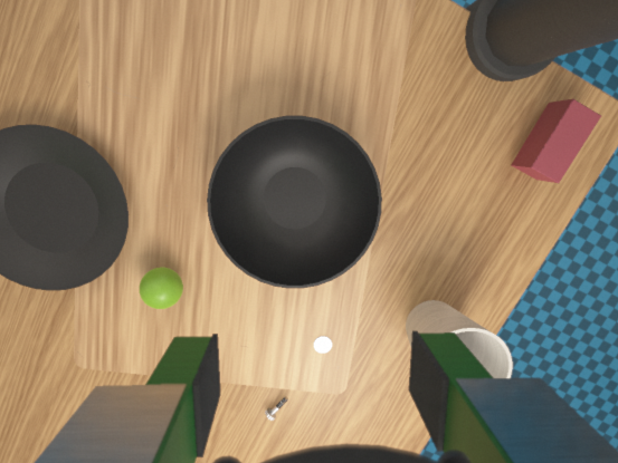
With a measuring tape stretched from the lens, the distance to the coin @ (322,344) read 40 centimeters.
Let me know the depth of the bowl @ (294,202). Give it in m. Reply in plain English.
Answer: The bowl @ (294,202) sits 0.368 metres from the camera.
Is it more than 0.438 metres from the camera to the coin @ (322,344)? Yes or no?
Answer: no
